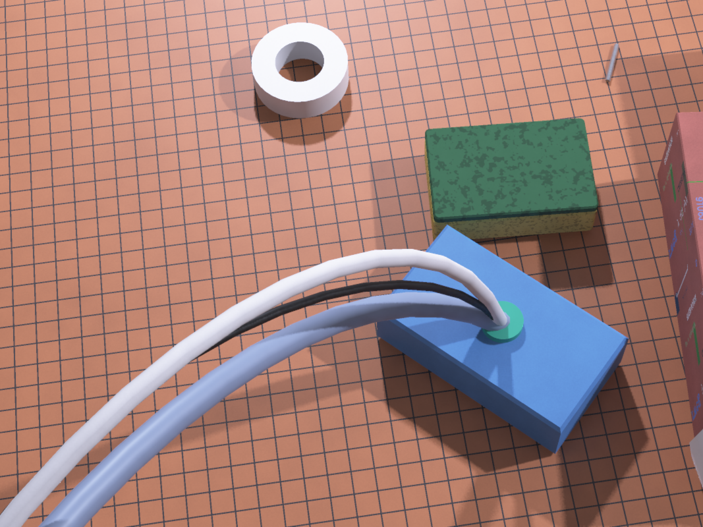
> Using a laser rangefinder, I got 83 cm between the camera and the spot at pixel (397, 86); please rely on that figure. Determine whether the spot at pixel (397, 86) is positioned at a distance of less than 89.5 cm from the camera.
Yep.
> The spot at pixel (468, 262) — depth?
73.7 cm.
